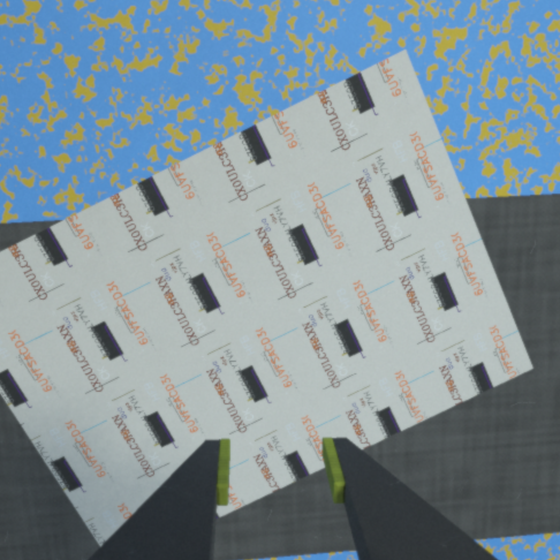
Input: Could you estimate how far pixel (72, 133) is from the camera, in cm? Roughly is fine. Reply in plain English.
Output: The camera is 32cm from pixel (72, 133).
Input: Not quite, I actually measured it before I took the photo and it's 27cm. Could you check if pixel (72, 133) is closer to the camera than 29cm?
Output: Yep.
